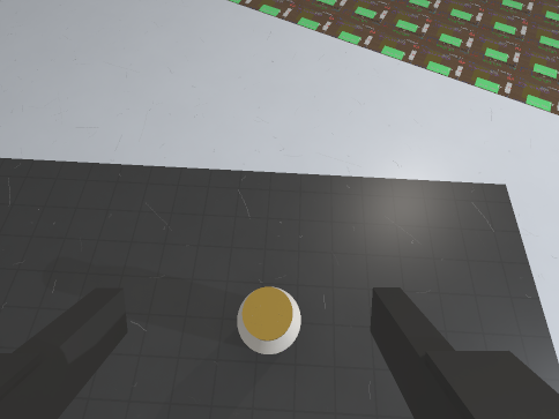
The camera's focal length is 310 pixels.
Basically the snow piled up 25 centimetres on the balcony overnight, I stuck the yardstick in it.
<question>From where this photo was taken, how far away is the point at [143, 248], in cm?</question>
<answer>~33.6 centimetres</answer>
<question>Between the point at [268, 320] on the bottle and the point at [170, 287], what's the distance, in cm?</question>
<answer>~17.3 centimetres</answer>
